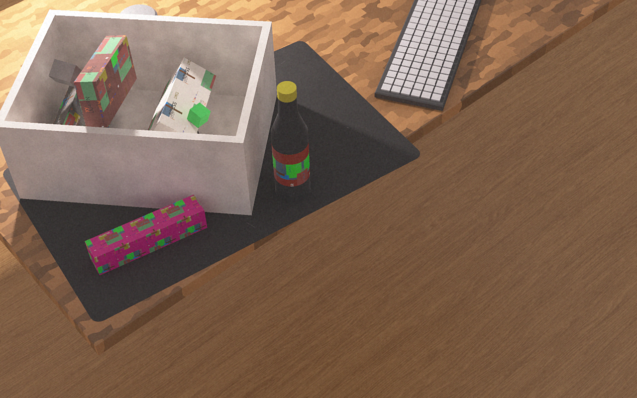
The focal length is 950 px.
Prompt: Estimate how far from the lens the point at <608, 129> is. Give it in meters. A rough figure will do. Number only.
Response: 2.9

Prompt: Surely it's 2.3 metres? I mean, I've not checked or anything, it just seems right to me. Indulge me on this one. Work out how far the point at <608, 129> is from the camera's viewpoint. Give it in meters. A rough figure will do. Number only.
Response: 2.9

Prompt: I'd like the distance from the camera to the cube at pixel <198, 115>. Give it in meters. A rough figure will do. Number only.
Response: 1.6

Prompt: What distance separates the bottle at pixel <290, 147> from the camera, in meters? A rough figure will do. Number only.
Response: 1.5

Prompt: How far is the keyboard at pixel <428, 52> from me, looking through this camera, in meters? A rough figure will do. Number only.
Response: 1.8

